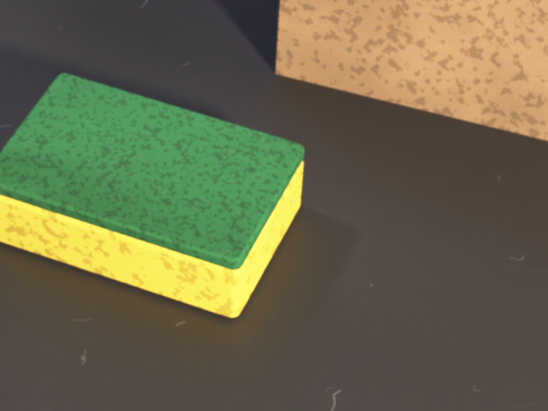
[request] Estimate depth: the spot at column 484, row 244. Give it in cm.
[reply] 68
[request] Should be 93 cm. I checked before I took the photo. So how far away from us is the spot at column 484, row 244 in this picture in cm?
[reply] 93
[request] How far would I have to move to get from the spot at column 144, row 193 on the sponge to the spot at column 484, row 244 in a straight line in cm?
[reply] 18
